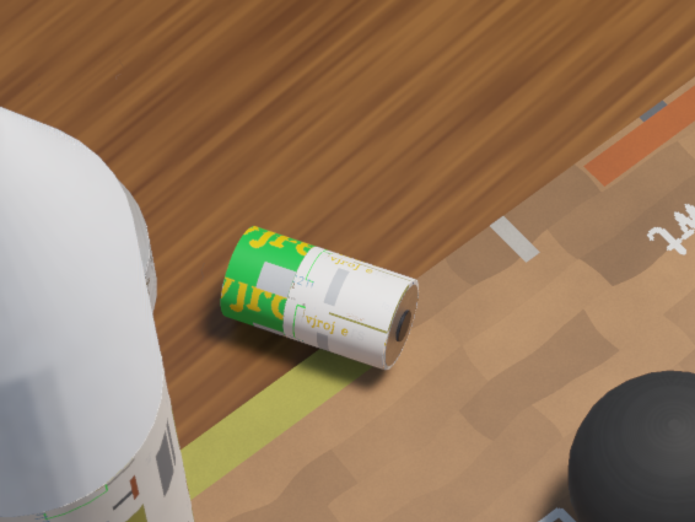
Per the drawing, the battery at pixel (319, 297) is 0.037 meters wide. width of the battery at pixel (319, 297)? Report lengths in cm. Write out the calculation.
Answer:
Physical size ≈ 3.7 cm (your figure)
Answer: 3.7 cm
